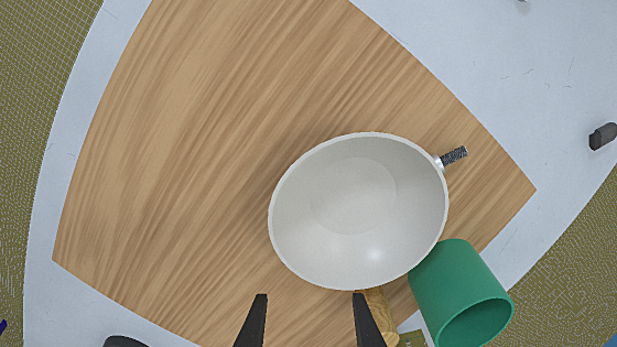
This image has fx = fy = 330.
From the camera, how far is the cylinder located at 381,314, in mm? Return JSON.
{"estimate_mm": 266}
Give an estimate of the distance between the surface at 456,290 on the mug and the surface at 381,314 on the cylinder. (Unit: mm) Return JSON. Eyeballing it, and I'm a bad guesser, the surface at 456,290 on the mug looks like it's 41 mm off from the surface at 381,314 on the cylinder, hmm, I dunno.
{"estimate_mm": 70}
